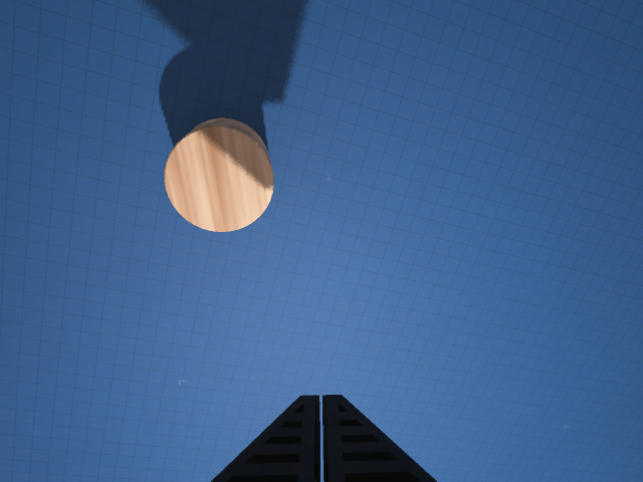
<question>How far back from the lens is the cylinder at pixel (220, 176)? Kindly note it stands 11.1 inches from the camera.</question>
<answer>11.1 inches</answer>
